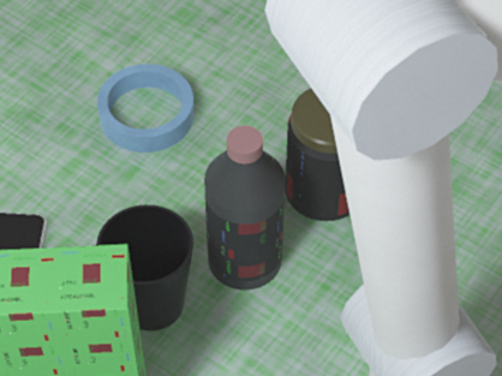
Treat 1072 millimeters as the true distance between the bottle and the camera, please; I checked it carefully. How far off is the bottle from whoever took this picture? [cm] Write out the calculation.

Depth ≈ 107.2 cm (your figure)
No estimate is needed, so the answer is 107.2 cm.
